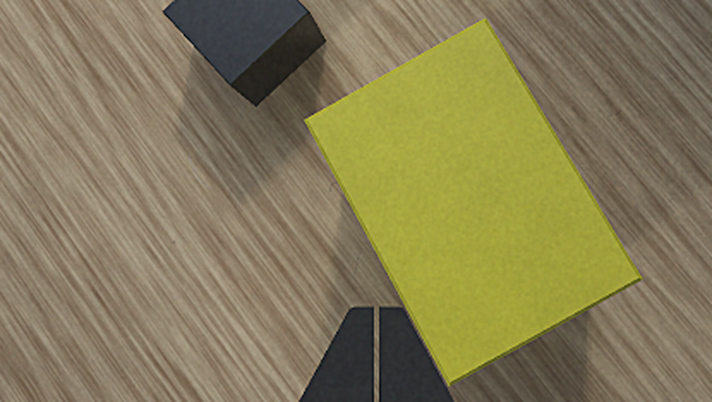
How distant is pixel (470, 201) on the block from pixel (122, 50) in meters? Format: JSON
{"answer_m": 0.116}

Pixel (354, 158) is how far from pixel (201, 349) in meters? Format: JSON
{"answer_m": 0.084}

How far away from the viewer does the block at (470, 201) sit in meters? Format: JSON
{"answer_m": 0.146}

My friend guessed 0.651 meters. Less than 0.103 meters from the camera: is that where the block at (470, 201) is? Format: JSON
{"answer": false}

